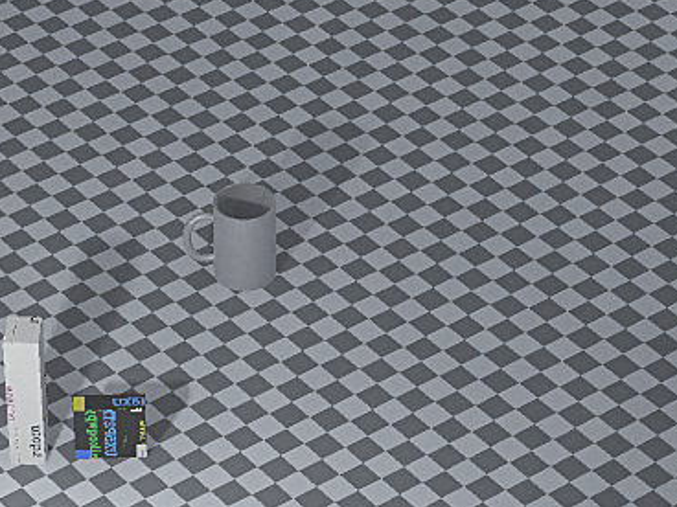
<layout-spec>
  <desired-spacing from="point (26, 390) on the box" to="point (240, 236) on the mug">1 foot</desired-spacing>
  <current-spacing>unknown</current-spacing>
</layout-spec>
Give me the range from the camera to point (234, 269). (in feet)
approx. 12.9 feet
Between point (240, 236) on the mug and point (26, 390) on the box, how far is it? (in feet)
approx. 1.3 feet
